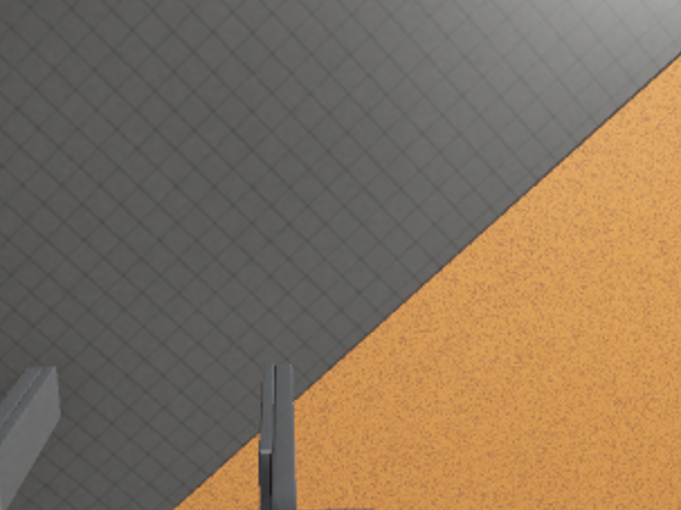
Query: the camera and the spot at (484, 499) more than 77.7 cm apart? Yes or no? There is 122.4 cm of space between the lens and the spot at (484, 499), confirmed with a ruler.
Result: Yes
